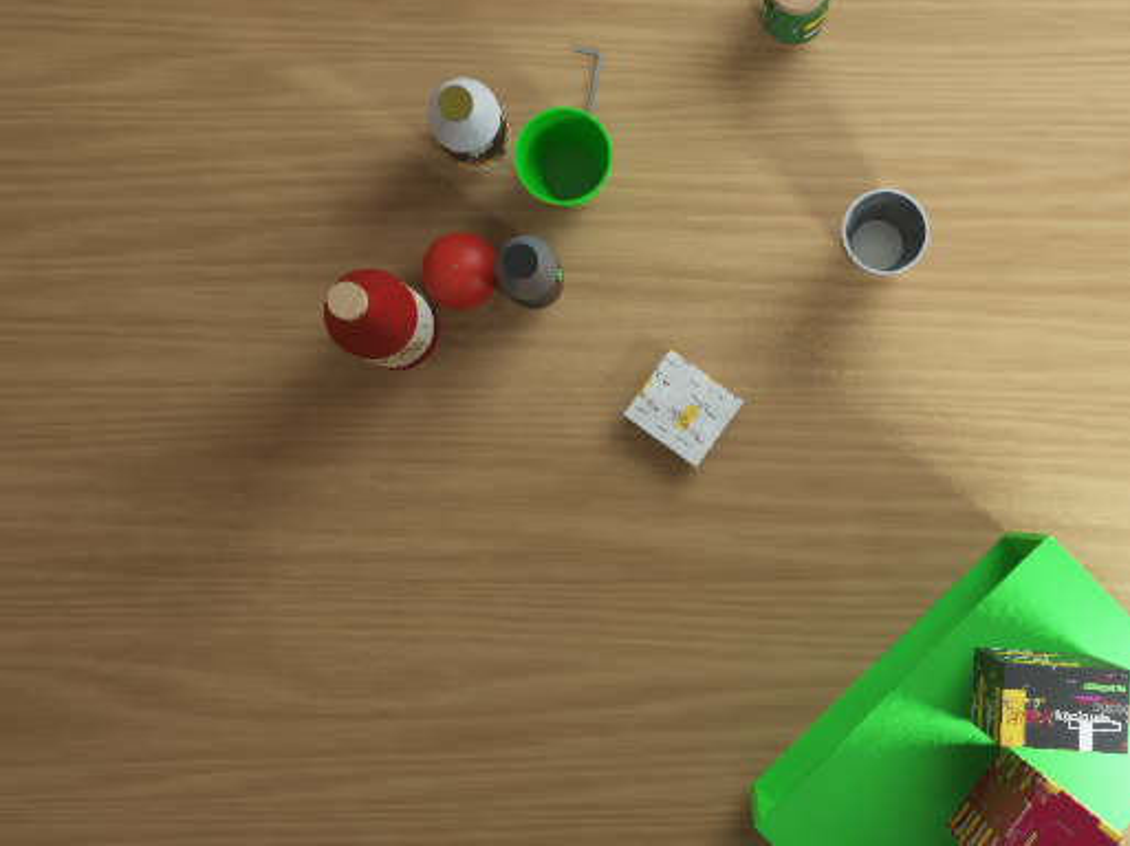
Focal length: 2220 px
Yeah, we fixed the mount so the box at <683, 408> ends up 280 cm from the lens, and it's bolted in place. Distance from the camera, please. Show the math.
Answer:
Distance from the camera ≈ 280.0 cm (from the question)
There's nothing to calculate: the depth is 280.0 cm.
